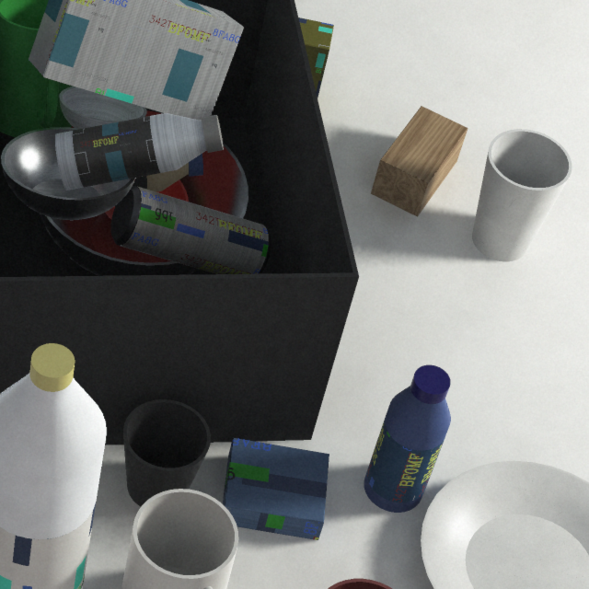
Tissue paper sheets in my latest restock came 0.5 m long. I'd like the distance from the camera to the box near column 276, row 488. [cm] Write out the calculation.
Real size ≈ 8.4 cm
Edges: (226, 480), (325, 497)
Size in pixels = √((325 − 226)² + (497 − 480)²) = 100 px
Focal length ≈ 1930 px
Distance = focal length × real size ÷ size in pixels = 1930 × 8.4 ÷ 100 = 162.1 cm
